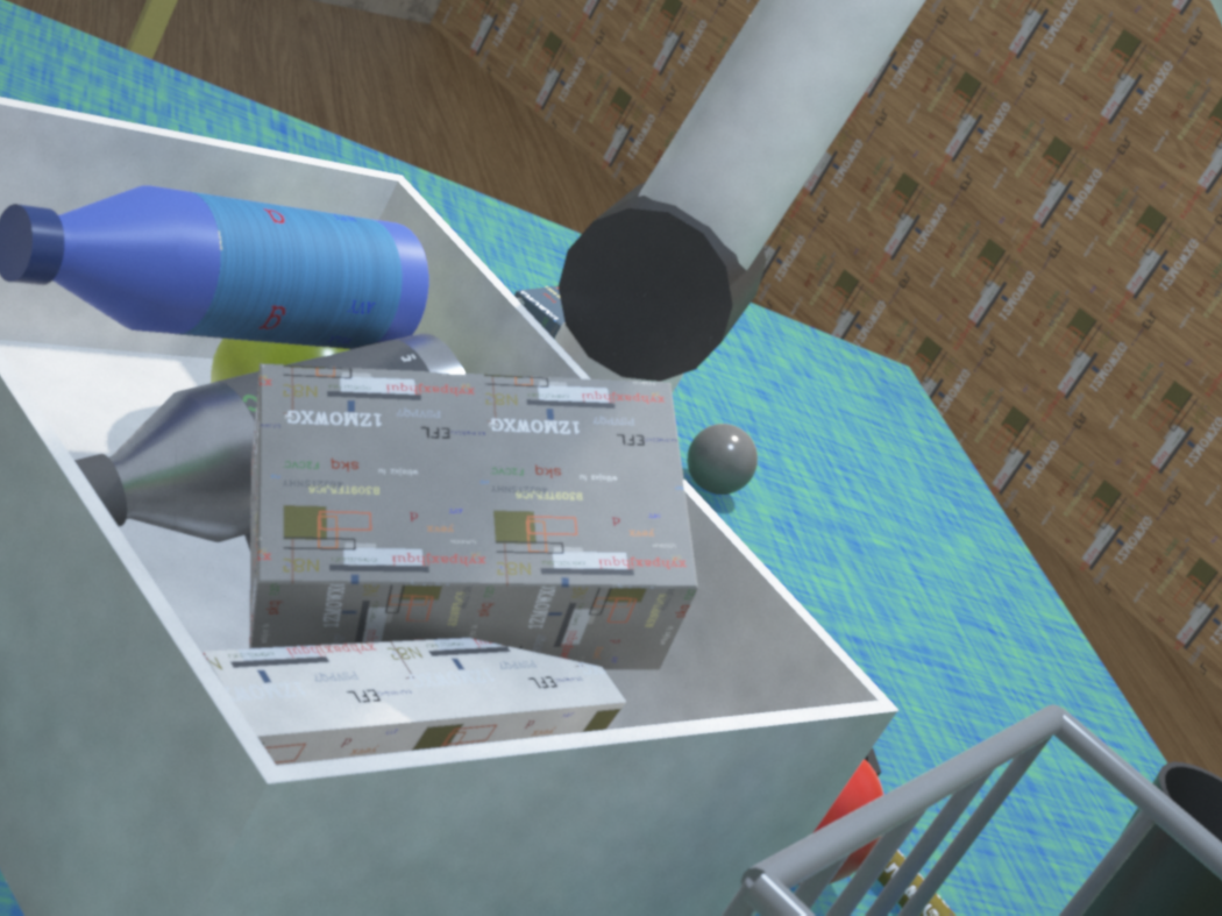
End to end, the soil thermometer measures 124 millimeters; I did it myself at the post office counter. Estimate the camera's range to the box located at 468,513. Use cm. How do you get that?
True span ≈ 15.5 cm
Endpoints: (251, 507), (688, 528)
Span in the image = sqrt((688 - 251)^2 + (528 - 507)^2) = 438 px
Focal length ≈ 1870 px
Depth = focal length * true span / span in the image = 1870 * 15.5 / 438 = 66.2 cm
